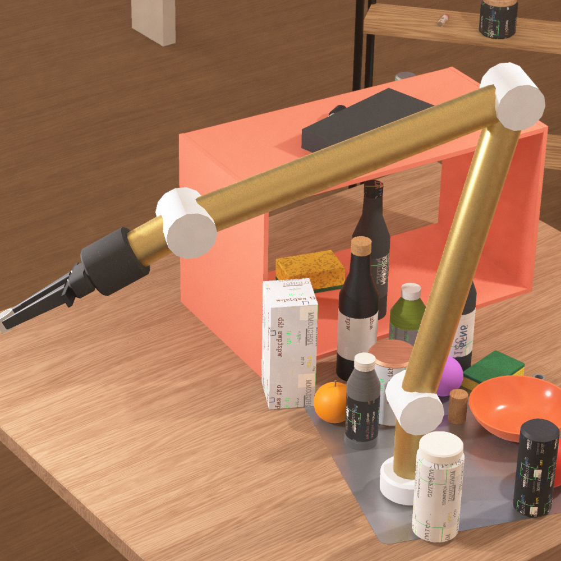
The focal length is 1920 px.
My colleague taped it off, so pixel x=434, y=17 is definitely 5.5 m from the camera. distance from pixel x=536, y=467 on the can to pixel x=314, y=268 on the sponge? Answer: around 0.8 m
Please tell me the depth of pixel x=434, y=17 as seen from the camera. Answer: 5.5 m
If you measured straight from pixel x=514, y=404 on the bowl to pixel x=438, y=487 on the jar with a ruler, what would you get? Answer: around 0.45 m
